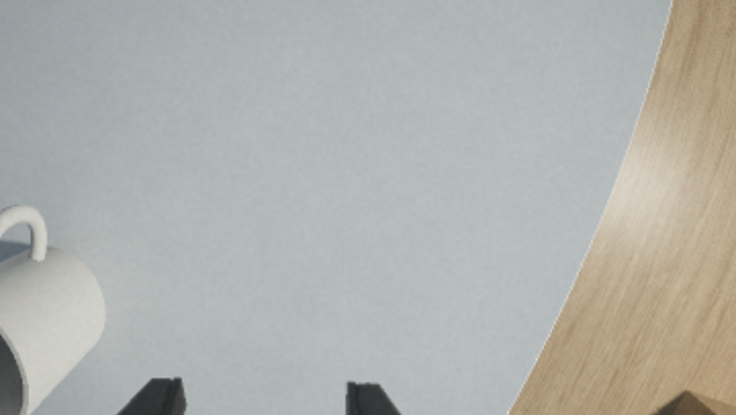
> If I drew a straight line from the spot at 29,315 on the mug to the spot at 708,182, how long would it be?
153.5 cm.
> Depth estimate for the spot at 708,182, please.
126.8 cm.
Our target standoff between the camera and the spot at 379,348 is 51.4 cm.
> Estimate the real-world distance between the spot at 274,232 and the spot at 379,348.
9.7 cm.
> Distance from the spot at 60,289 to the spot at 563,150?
30.5 cm.
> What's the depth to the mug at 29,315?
21.7 cm.
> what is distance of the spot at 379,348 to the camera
32 cm.
